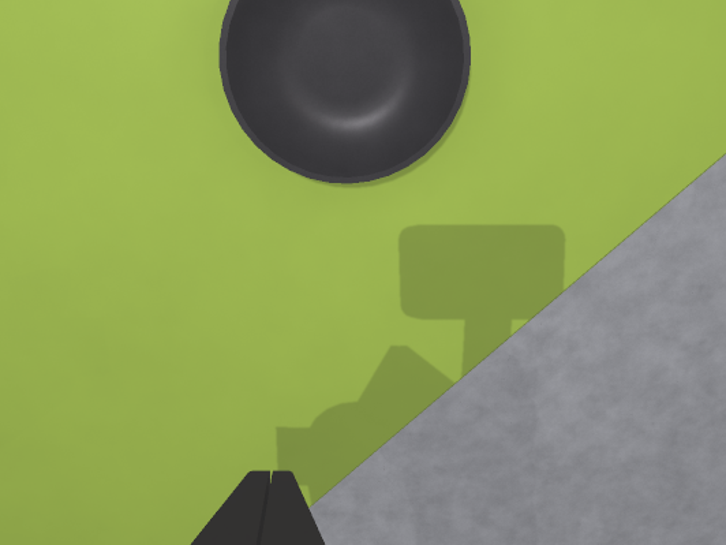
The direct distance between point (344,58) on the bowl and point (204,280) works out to 136 mm.
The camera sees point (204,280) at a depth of 378 mm.
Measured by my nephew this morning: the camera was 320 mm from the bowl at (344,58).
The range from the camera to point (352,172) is 325 mm.
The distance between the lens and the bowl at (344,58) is 320 mm.
